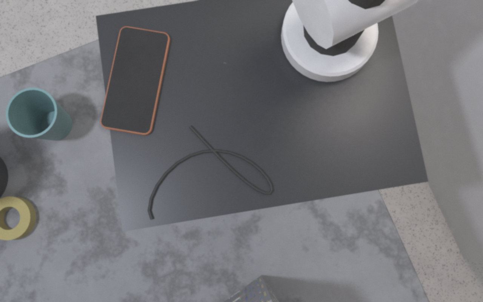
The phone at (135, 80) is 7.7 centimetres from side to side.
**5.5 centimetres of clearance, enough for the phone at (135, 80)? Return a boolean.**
false

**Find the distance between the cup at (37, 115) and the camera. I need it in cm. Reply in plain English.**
66.9 centimetres.

